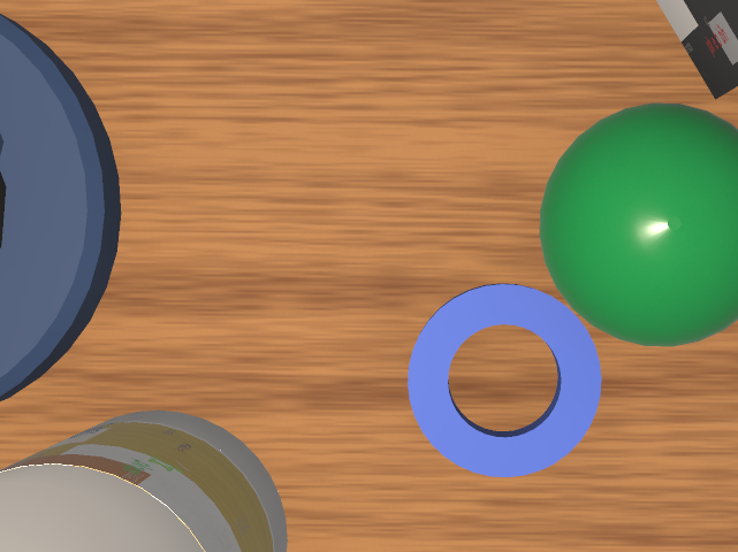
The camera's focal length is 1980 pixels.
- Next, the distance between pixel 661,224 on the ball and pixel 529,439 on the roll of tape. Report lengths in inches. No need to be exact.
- about 3 inches
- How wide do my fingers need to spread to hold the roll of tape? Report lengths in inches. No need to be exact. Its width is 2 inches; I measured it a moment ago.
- 2 inches
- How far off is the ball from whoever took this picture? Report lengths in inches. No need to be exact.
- about 19 inches
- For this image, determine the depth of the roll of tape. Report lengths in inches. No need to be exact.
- about 21 inches
